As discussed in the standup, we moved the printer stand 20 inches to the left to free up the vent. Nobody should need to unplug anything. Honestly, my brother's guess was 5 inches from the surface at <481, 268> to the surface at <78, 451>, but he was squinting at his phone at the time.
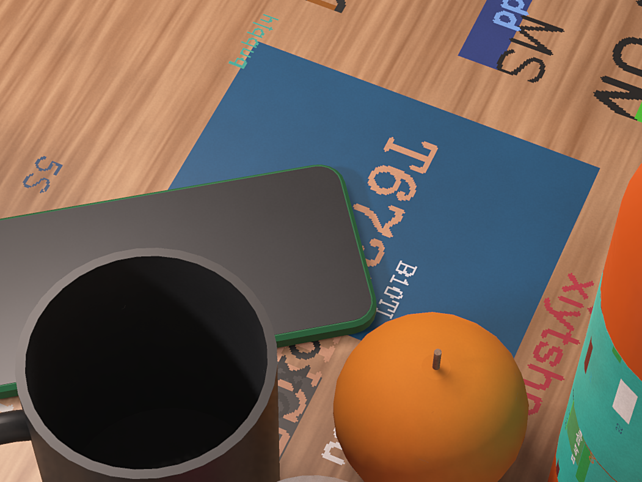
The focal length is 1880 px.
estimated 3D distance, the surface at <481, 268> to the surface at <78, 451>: 6.6 inches
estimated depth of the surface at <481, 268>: 28.2 inches
